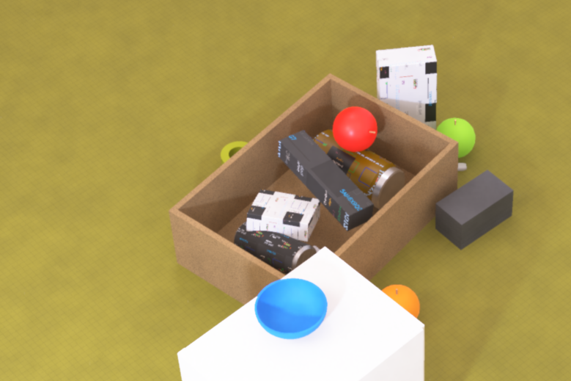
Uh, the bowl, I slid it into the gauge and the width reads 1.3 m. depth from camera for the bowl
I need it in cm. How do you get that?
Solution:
1.3 m can't be right, so I'll go by the picture.
True span: about 9.3 cm
Endpoints: (254, 308), (327, 308)
Span in the image = 327 - 254 = 73 px
Focal length: about 1630 px
Distance = focal length * true span / span in the image = 1630 * 9.3 / 73 = 207.7 cm
